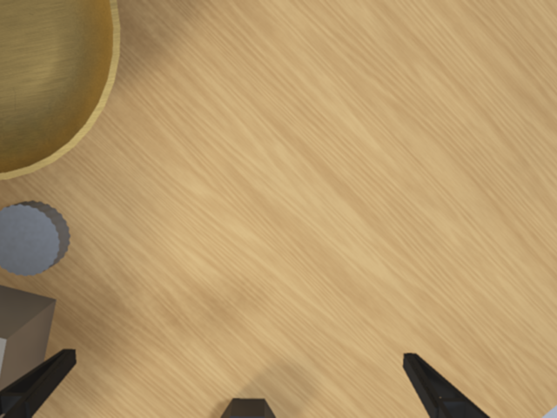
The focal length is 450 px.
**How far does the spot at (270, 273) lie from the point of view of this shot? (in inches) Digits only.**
9.7

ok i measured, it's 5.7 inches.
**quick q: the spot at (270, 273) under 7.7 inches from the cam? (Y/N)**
Y.

